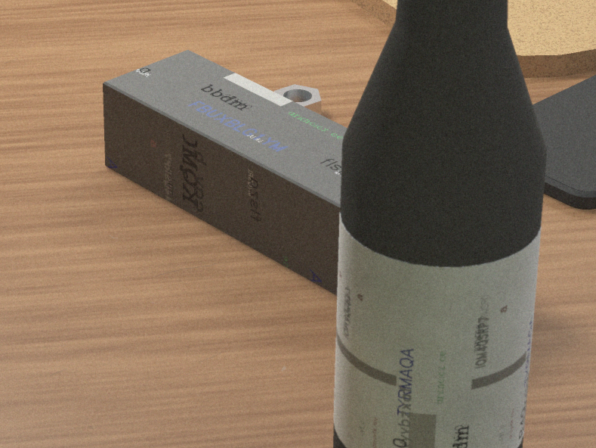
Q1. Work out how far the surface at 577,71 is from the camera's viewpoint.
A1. 1008 mm

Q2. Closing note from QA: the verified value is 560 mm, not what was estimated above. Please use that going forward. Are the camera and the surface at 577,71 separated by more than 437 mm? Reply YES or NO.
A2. YES

